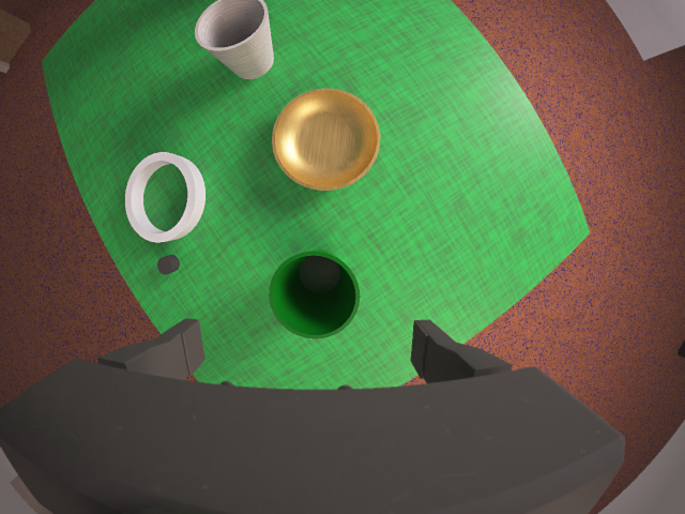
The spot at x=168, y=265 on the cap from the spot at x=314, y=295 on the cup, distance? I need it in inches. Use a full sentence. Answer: A straight line from the spot at x=168, y=265 on the cap to the spot at x=314, y=295 on the cup would be 6.3 inches long.
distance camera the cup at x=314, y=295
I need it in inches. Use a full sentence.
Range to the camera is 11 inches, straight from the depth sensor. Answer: Seen from the camera, the cup at x=314, y=295 lies at a depth of 11 inches.
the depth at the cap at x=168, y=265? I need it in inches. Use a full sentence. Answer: The cap at x=168, y=265 has a depth from the camera of 10.4 inches.
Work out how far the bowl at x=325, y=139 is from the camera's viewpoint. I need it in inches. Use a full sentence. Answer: The depth of the bowl at x=325, y=139 is 10.4 inches.
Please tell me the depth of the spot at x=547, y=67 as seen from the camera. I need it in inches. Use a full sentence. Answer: The spot at x=547, y=67 sits 32.3 inches from the camera.
